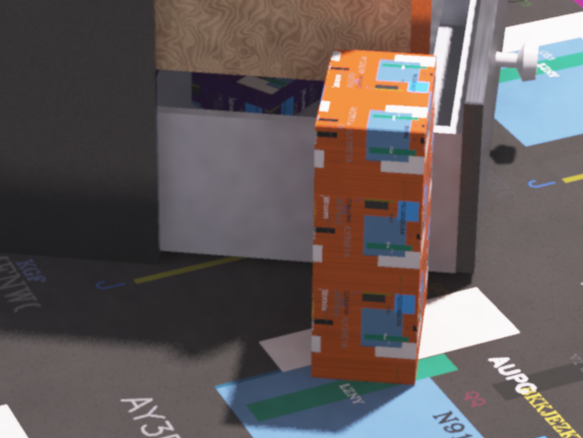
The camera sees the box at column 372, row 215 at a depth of 1.45 m.
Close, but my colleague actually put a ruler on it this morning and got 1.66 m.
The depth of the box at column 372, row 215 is 1.66 m.
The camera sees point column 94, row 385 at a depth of 1.72 m.
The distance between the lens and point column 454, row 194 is 1.81 m.
